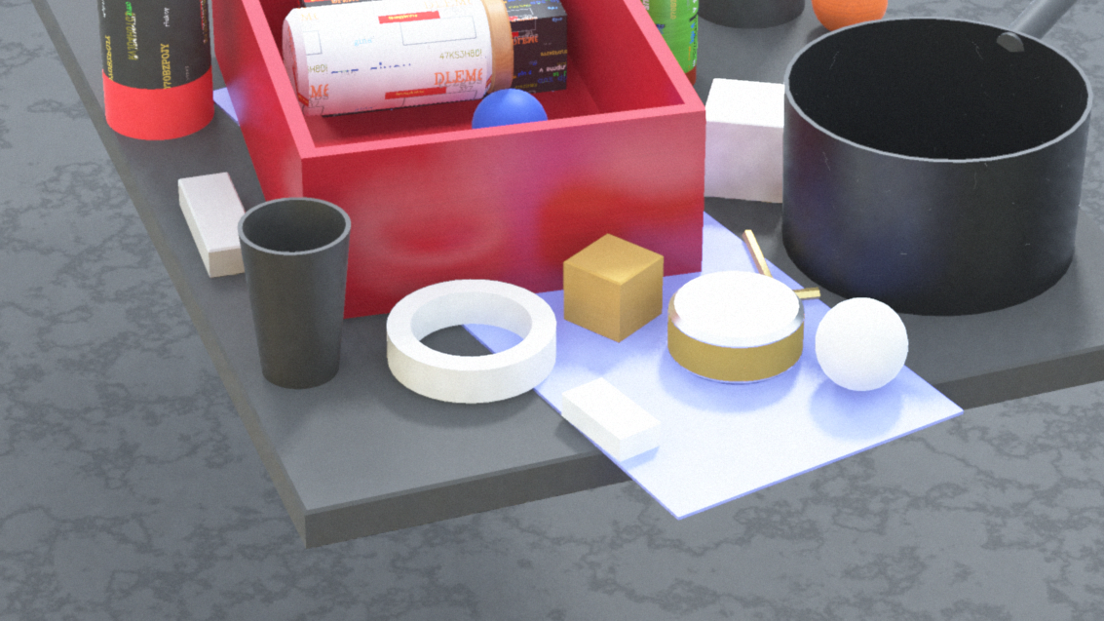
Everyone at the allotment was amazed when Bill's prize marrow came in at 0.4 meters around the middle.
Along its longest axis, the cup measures 0.1 meters.
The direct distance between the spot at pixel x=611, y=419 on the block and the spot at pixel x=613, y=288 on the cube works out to 0.1 meters.
